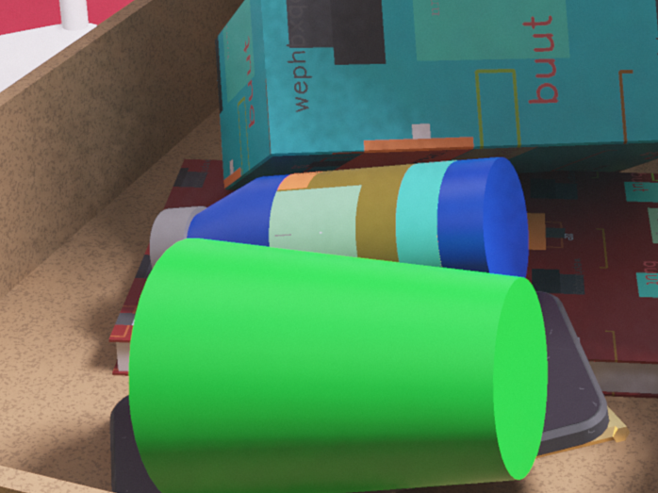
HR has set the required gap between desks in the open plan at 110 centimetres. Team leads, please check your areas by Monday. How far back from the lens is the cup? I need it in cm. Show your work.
Actual size ≈ 6.3 cm
Edges: (337, 255), (337, 492)
Size in pixels = 492 - 255 = 237 px
Focal length ≈ 1610 px
Depth = focal length × actual size / size in pixels = 1610 × 6.3 / 237 = 42.8 cm
